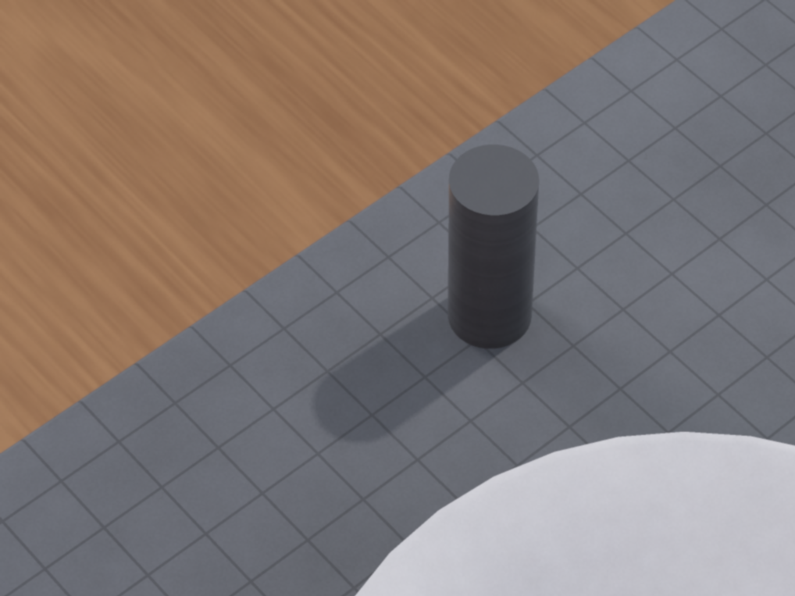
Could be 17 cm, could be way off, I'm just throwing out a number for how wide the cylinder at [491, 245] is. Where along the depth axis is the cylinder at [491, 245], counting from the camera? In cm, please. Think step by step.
Actual size ≈ 2.4 cm
Edge pixels: (448, 245), (535, 248)
Size in the image = sqrt((535 - 448)^2 + (248 - 245)^2) = 87 px
Focal length ≈ 2550 px
Depth = focal length * actual size / size in the image = 2550 * 2.4 / 87 = 70.3 cm
